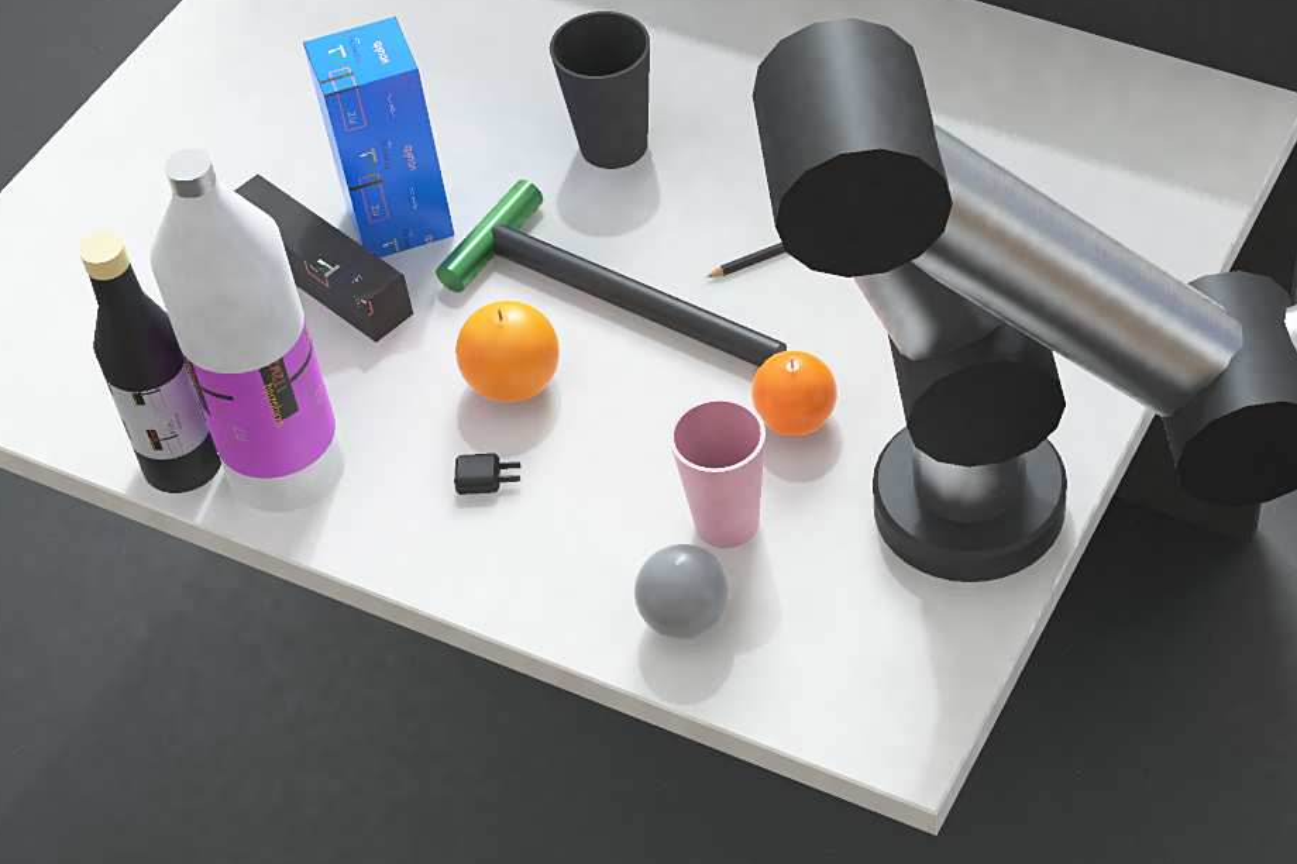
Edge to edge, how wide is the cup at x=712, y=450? For the cup at x=712, y=450, the width is 0.06 m.
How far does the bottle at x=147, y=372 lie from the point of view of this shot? Along the camera's viewing axis, the bottle at x=147, y=372 is 1.74 m out.
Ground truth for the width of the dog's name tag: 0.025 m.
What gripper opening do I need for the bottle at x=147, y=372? The bottle at x=147, y=372 has a width of 0.06 m.
